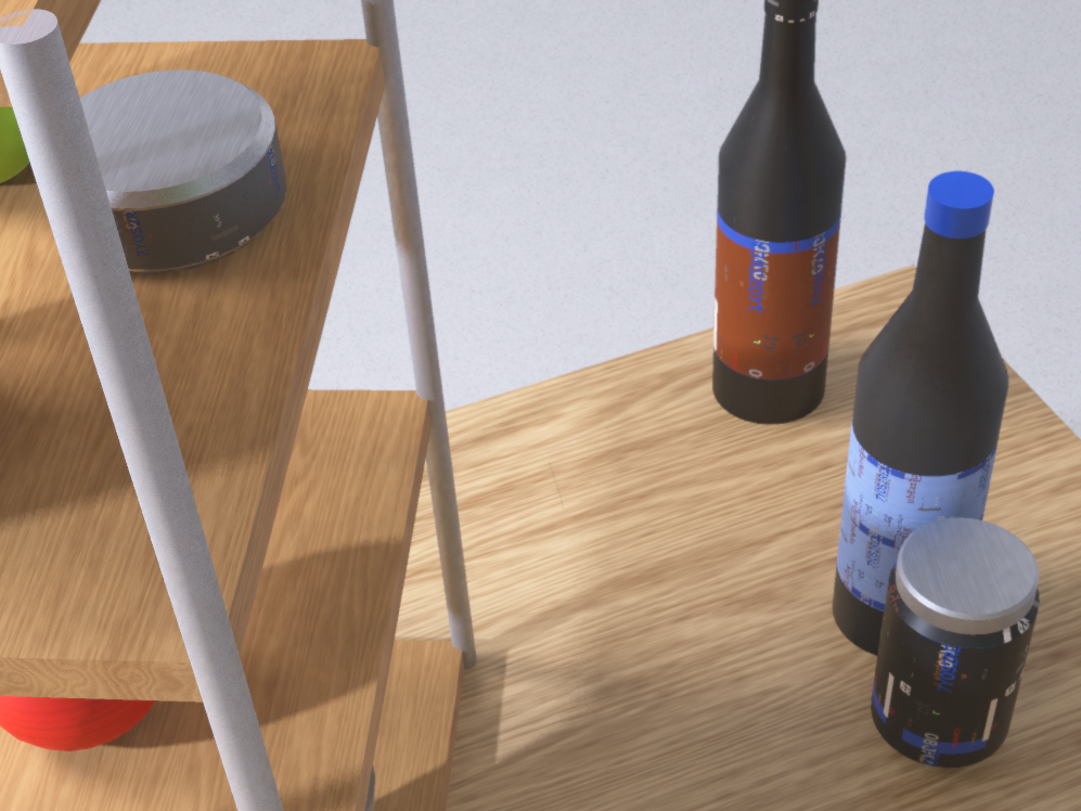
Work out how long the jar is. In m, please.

0.139

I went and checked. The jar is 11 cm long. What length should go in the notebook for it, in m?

0.11

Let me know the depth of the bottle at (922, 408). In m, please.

0.655

